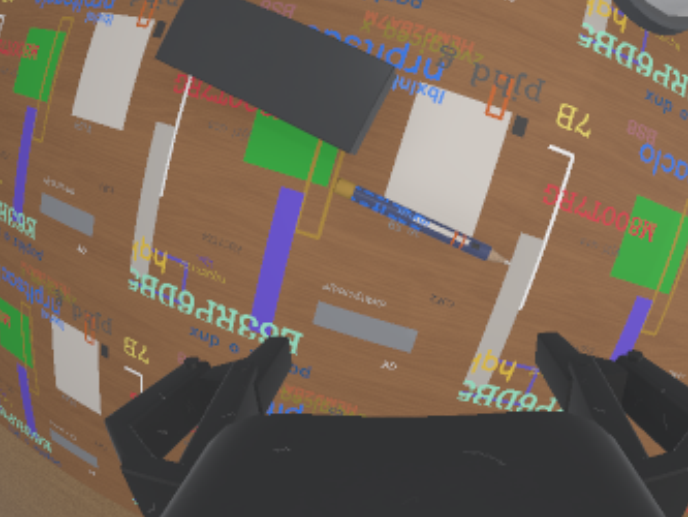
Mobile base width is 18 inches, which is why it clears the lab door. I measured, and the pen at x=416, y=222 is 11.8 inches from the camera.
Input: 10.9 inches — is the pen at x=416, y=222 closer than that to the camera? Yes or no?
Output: no
